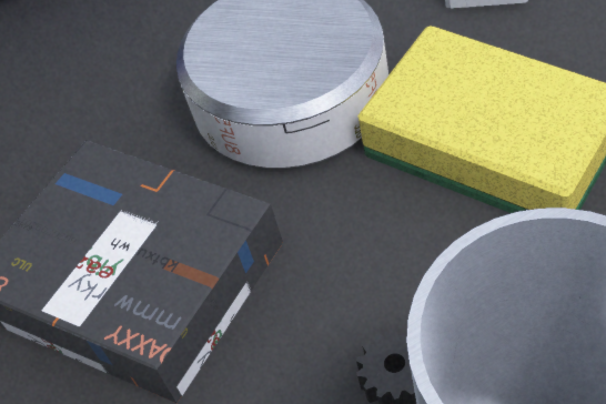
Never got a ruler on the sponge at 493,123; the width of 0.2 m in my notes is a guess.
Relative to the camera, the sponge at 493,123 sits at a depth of 0.371 m.
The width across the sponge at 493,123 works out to 0.062 m.
